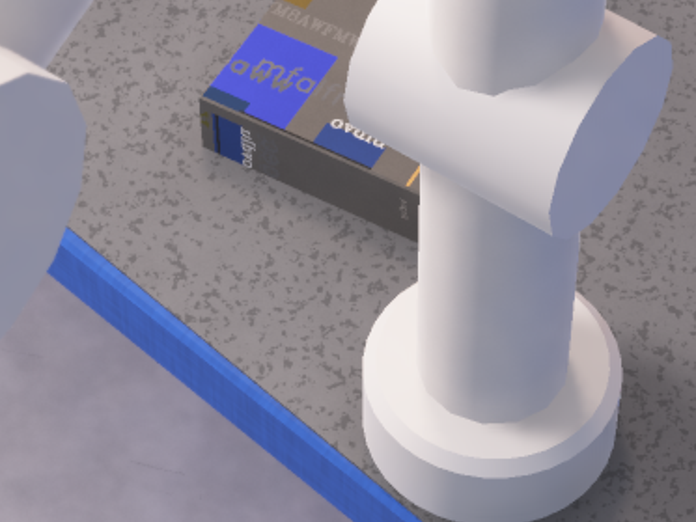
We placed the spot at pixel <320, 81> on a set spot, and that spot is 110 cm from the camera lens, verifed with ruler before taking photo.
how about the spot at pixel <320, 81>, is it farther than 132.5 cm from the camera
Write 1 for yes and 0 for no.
0
